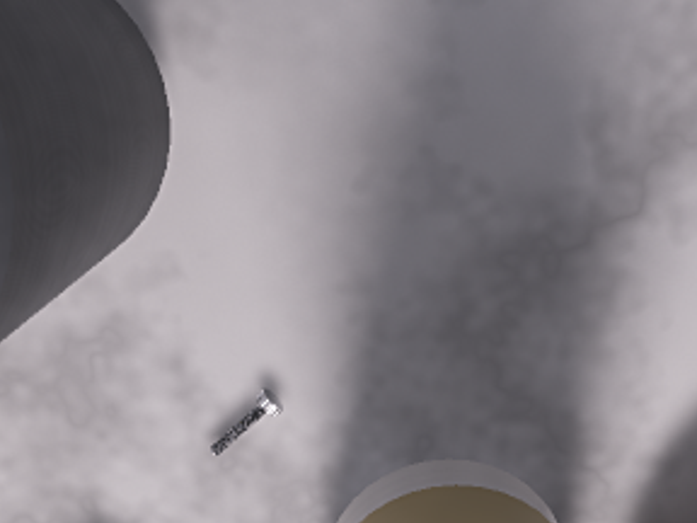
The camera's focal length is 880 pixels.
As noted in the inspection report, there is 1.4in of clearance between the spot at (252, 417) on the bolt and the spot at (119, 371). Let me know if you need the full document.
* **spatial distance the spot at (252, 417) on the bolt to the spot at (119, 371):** 1.4in
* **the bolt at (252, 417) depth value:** 8.5in
